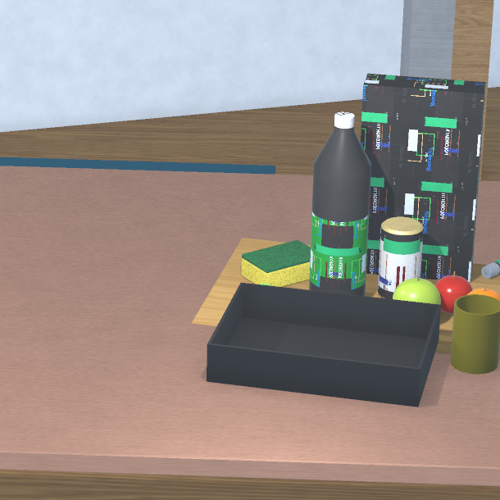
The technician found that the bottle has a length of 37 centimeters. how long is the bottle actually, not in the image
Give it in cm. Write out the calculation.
Actual span ≈ 37.0 cm (given)
No estimate is needed, so the answer is 37.0 cm.
